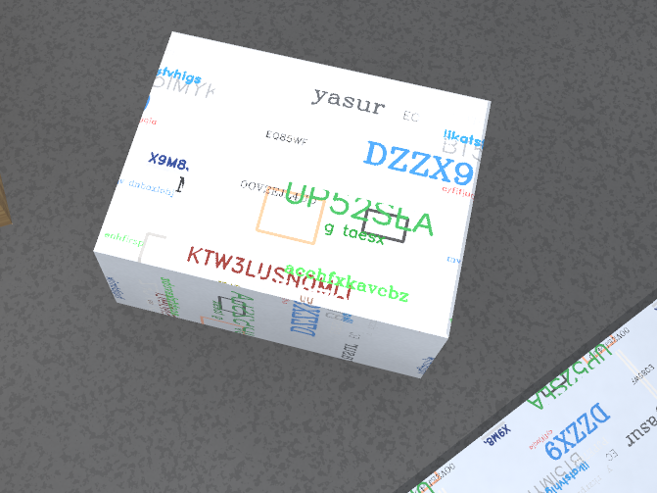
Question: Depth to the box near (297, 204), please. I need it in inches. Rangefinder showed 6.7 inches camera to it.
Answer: 6.7

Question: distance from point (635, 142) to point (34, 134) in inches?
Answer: 5.7

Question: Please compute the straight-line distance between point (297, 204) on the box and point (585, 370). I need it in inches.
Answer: 36.3

